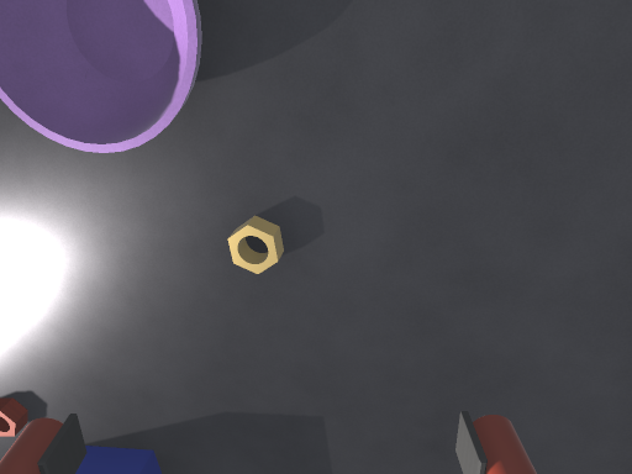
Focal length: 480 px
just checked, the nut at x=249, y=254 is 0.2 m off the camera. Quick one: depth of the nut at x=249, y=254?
0.2 m.
